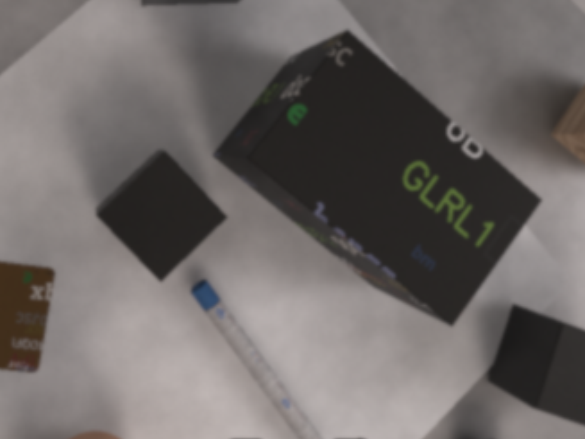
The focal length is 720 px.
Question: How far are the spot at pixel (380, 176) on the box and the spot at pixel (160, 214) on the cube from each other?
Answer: 10.4 cm

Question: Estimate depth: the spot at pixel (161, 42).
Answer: 37.4 cm

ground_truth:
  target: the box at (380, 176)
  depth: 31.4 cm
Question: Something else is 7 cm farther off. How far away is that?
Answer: 38.4 cm

